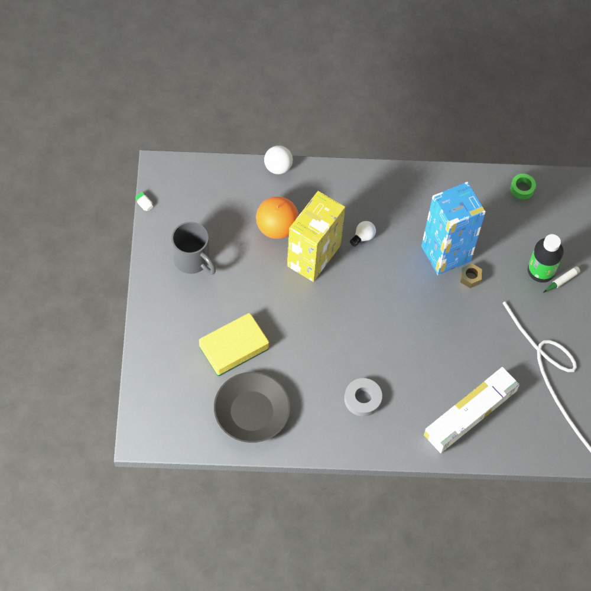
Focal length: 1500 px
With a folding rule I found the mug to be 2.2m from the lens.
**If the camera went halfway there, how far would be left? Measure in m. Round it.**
1.1

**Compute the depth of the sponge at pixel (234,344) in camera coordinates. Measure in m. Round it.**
2.1

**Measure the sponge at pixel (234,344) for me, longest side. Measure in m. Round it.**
0.1

